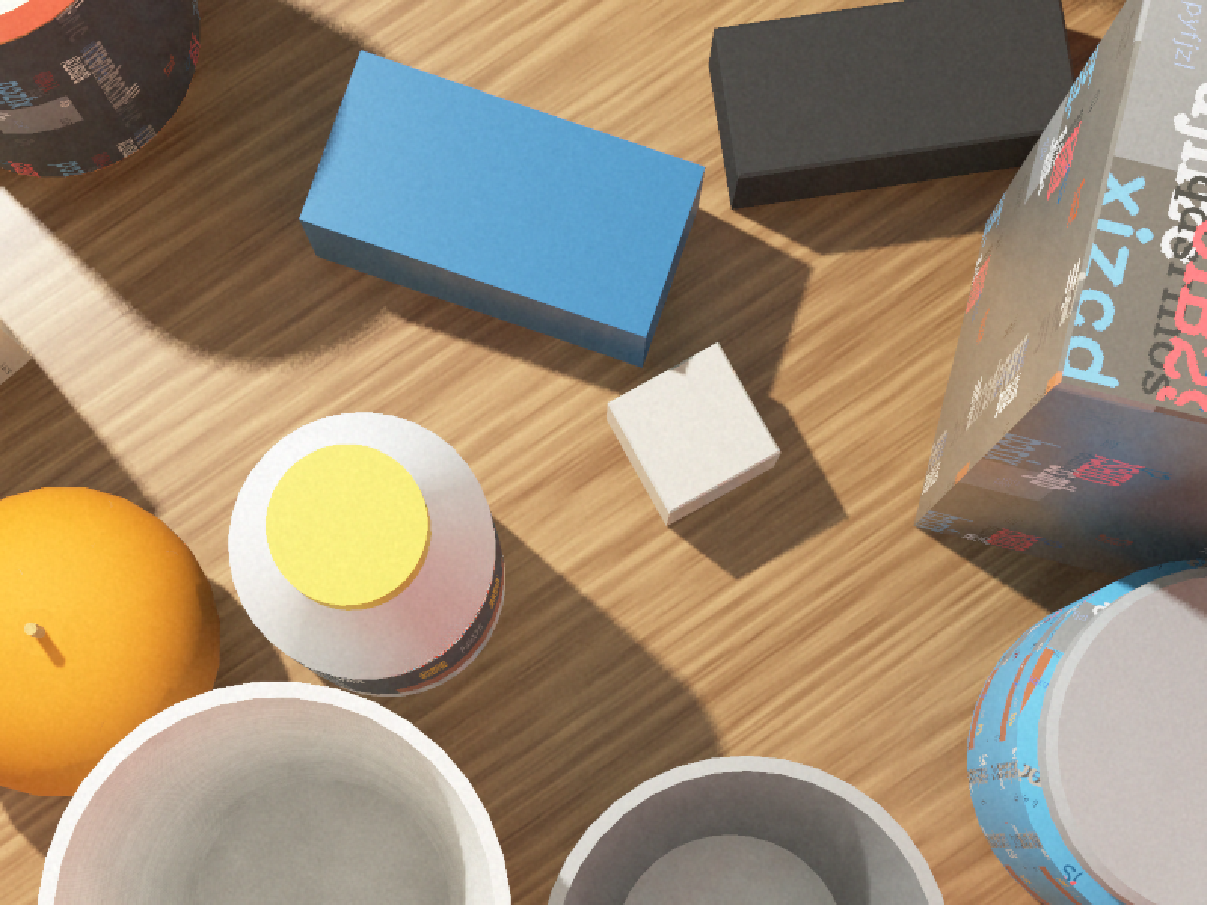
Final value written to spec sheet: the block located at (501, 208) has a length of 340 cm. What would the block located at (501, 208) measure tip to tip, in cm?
Roughly 7.9 cm. The 340 cm figure must have the wrong number or unit.
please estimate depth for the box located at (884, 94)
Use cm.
~67.9 cm
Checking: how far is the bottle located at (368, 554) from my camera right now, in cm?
~57.7 cm
